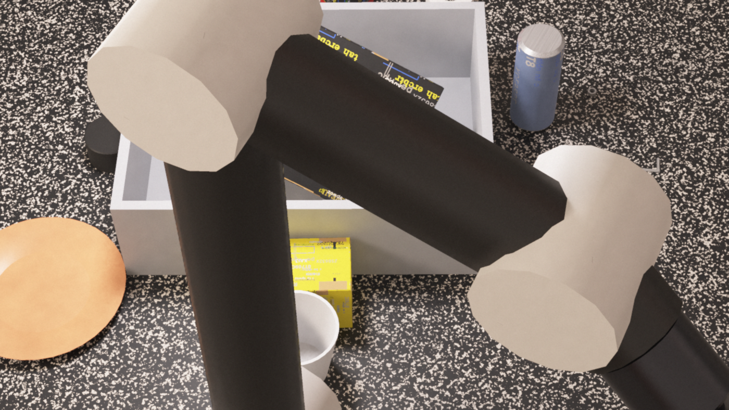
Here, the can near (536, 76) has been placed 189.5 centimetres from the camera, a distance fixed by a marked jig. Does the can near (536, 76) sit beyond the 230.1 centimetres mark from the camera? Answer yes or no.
no
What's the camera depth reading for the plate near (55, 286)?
about 183.5 centimetres
